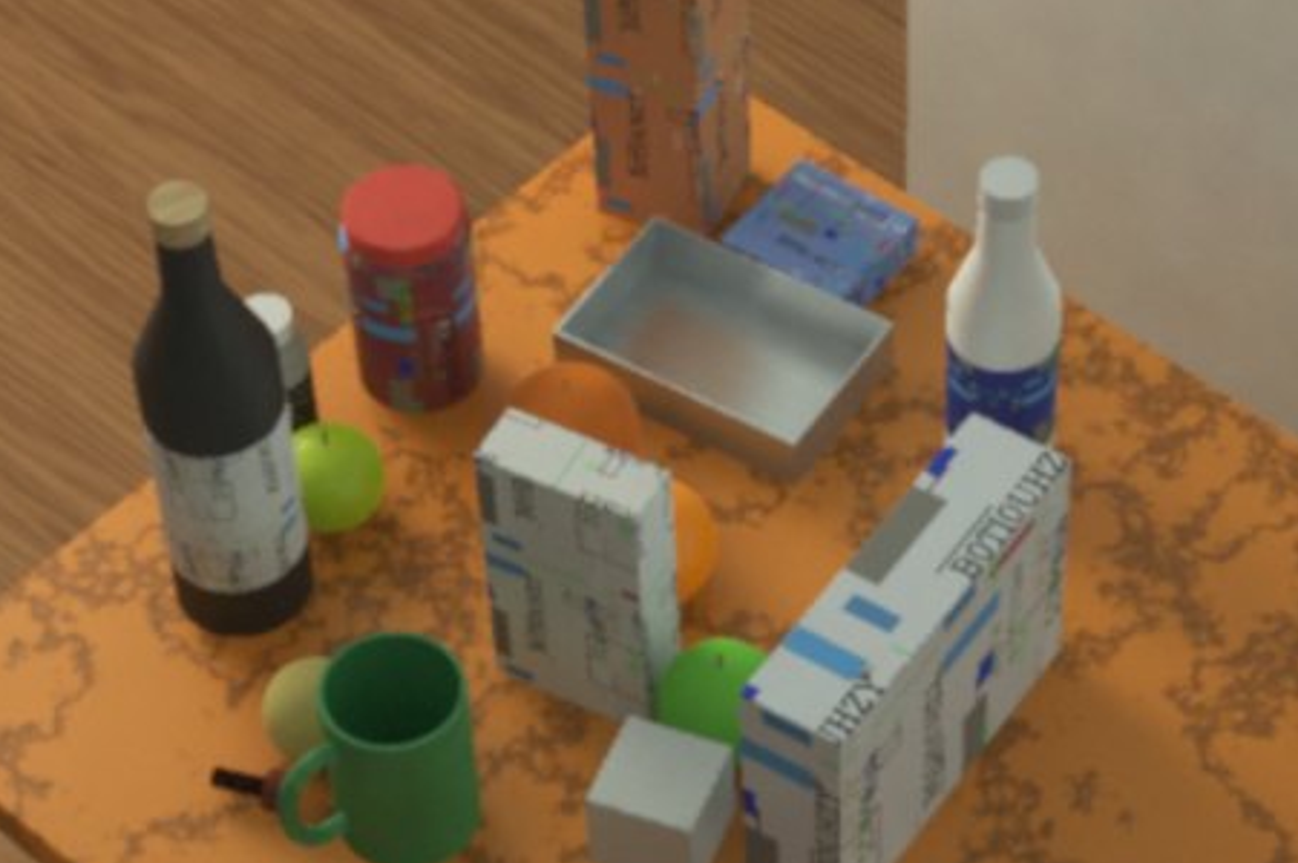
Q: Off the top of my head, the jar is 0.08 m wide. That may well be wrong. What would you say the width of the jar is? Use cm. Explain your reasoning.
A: Depth: about 239.0 cm
Edges: (350, 297), (475, 281)
Size in pixels = sqrt((475 - 350)^2 + (297 - 281)^2) = 126 px
Focal length: about 4360 px
True size = depth * size in pixels / focal length = 239.0 * 126 / 4360 = 6.9 cm
